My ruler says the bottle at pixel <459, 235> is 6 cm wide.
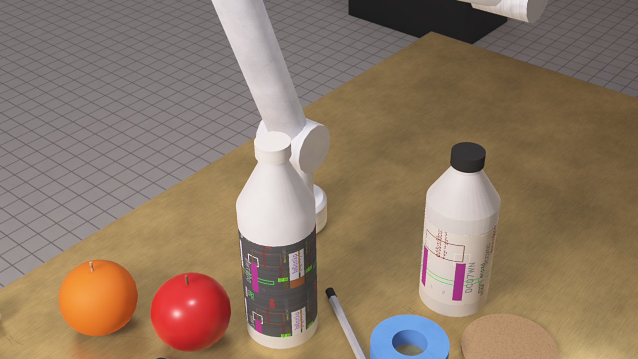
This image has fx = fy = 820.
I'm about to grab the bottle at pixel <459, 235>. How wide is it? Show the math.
Actual size ≈ 6.0 cm (from the question)
So the width is 6.0 cm.
